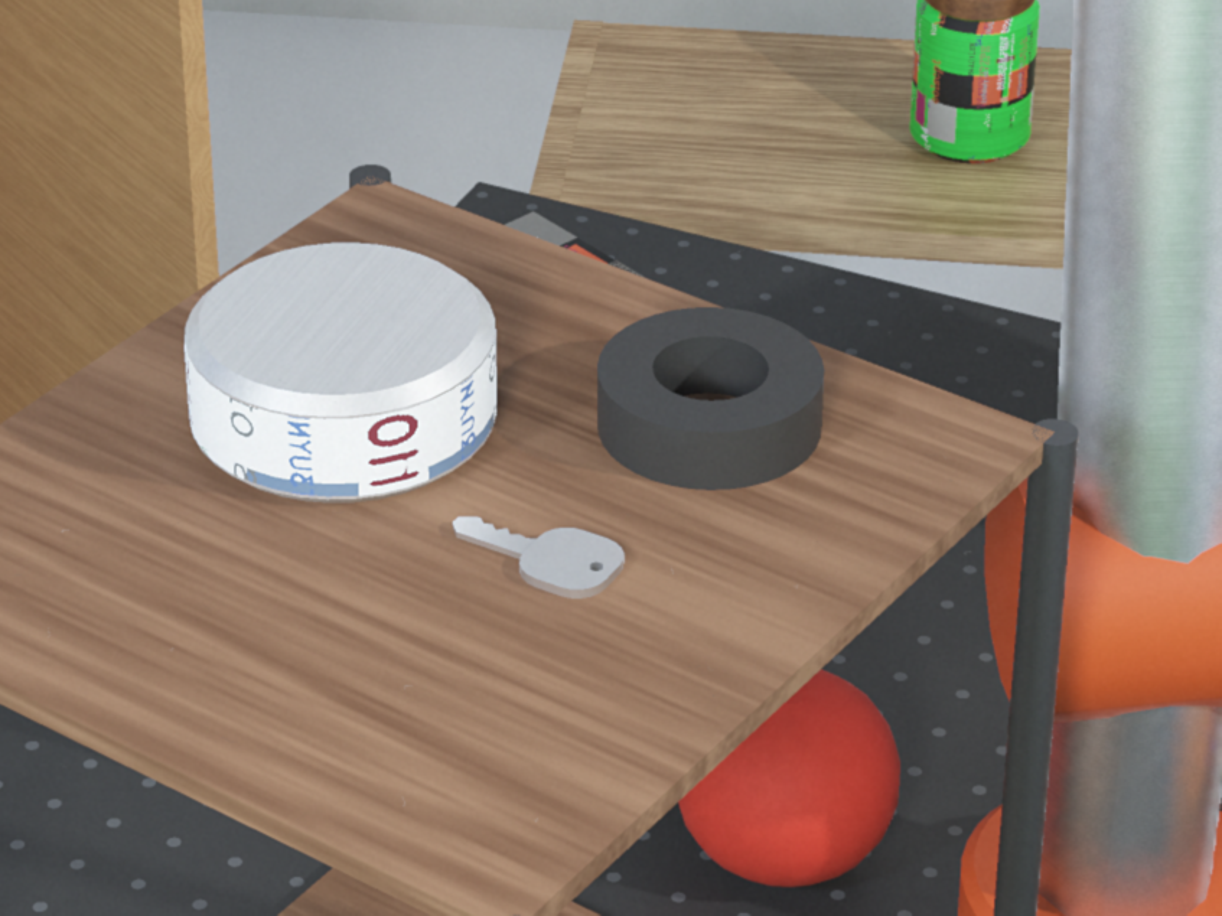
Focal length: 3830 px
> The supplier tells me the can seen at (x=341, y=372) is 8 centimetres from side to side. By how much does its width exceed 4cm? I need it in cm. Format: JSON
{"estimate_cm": 4}
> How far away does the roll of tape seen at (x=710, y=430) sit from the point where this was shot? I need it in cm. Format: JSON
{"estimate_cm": 99}
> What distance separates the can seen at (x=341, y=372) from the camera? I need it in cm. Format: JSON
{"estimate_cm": 98.6}
